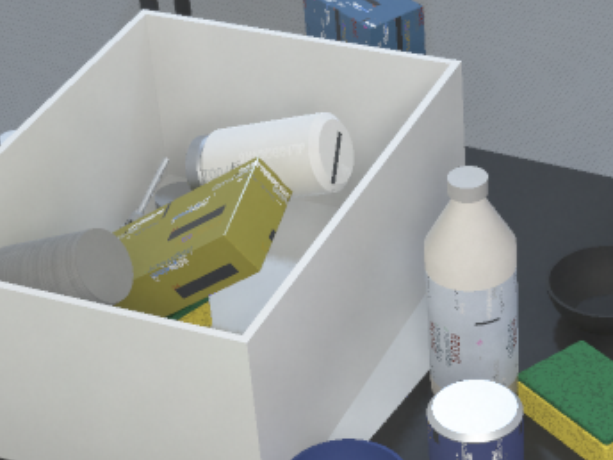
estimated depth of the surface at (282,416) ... 1.44m
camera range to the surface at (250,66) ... 1.74m
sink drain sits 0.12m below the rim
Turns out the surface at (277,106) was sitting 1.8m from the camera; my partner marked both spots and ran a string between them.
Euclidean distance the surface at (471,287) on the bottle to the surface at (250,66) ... 0.37m
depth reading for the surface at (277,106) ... 1.8m
